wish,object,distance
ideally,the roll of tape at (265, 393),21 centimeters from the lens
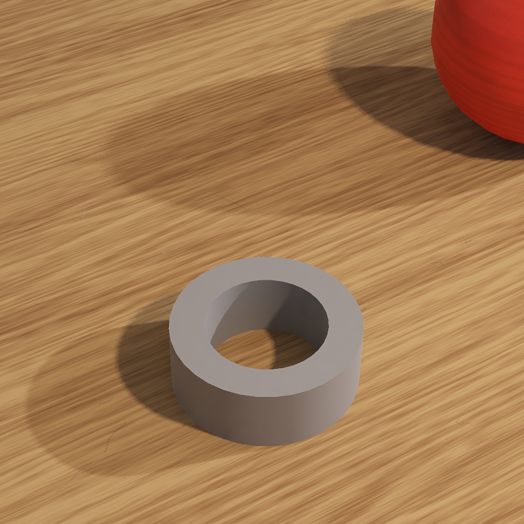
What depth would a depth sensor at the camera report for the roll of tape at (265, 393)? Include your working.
True size ~ 4.8 cm
Endpoints: (170, 351), (361, 351)
Size in pixels = 361 - 170 = 191 px
Focal length ~ 1320 px
Distance from the camera = focal length * true size / size in pixels = 1320 * 4.8 / 191 = 33.2 cm
